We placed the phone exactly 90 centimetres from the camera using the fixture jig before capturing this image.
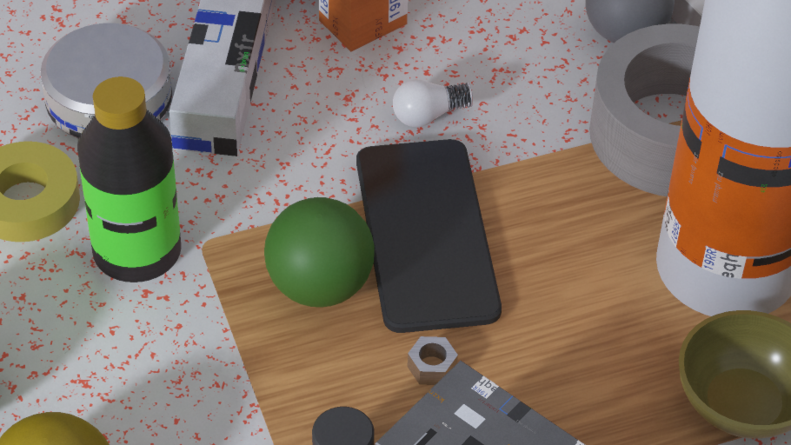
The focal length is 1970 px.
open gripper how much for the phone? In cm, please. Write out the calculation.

Distance from the camera ≈ 90.0 cm (as stated)
Endpoints: (373, 244), (483, 225)
Size in the image = √((483 - 373)² + (244 - 225)²) = 112 px
Real size = distance from the camera × size in the image / focal length = 90.0 × 112 / 1970 = 5.1 cm
